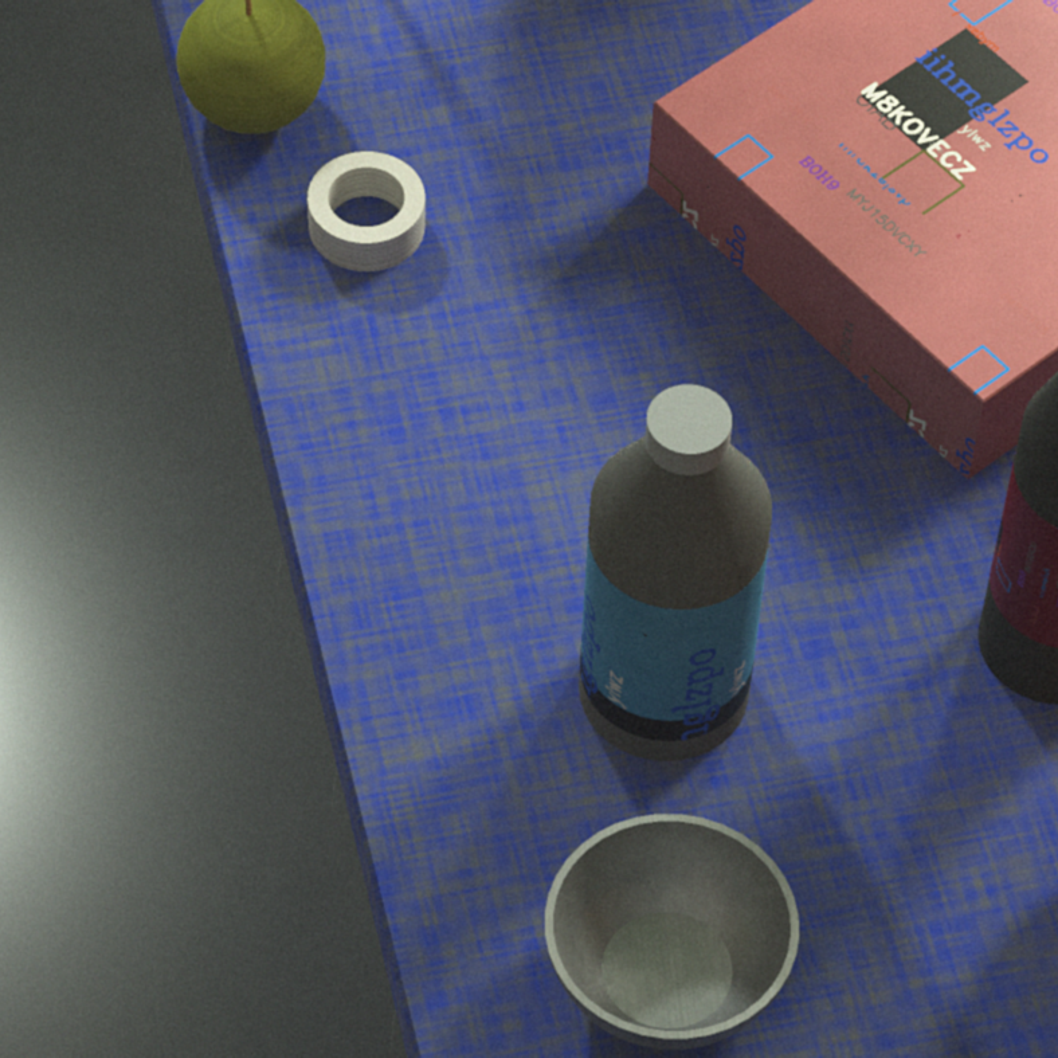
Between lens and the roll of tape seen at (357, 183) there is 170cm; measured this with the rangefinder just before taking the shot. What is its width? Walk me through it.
Depth ≈ 170.0 cm (from the question)
Endpoints: (309, 211), (423, 211)
Apparent size = 423 - 309 = 114 px
Focal length ≈ 4000 px
Physical size = depth · apparent size / focal length = 170.0 · 114 / 4000 = 4.8 cm
